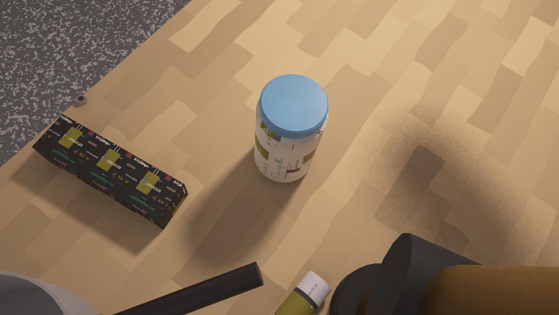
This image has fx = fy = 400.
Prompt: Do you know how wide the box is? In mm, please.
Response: Around 55 mm.

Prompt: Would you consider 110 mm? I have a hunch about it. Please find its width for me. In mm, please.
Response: Around 55 mm.

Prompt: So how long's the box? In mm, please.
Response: Around 182 mm.

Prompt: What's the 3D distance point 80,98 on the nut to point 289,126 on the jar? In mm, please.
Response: Around 319 mm.

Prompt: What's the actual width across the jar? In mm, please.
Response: Around 71 mm.

